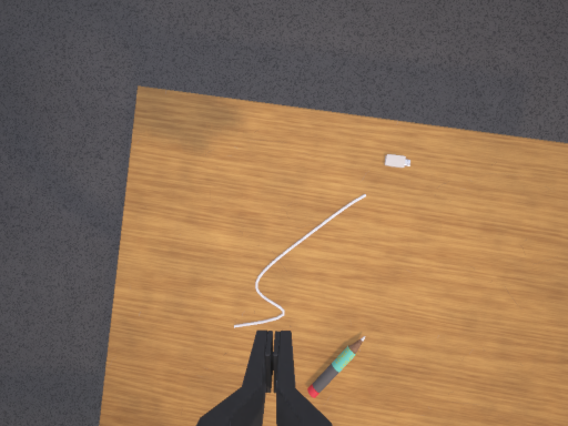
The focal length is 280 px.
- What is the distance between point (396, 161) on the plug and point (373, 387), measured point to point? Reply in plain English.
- Looks like 29 cm.
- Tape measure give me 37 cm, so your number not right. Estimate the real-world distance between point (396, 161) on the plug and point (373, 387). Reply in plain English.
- Straight line: 37 cm.
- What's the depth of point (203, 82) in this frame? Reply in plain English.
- That's 139 cm.
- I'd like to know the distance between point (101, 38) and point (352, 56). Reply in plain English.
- It comes to 122.9 cm.
